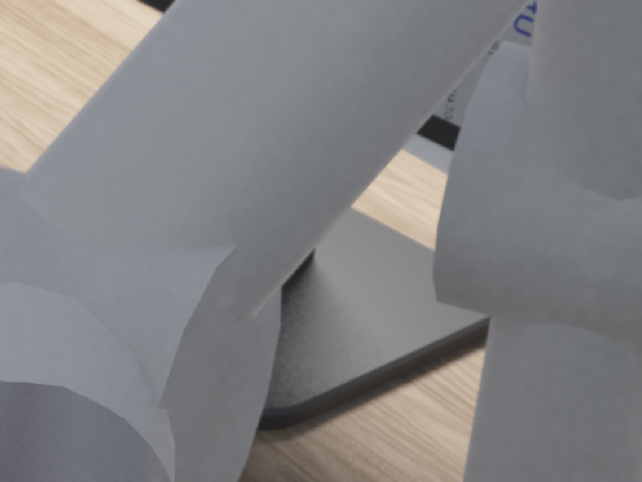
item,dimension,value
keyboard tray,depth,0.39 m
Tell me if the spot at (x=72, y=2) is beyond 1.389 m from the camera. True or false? false
